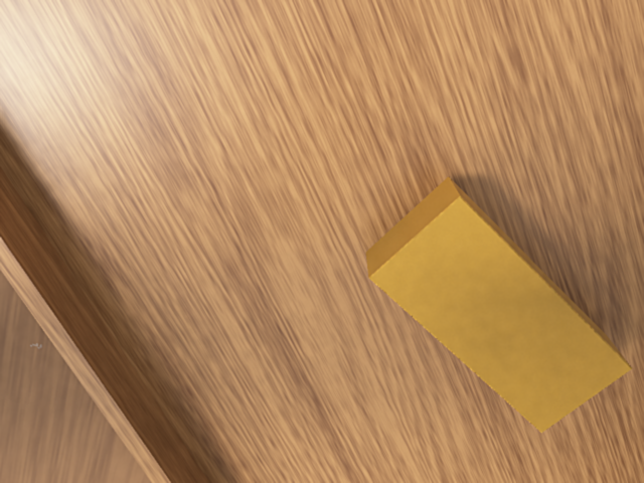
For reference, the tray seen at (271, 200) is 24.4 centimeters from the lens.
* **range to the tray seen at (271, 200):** 24.4 centimeters
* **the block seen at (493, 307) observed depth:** 23.3 centimeters
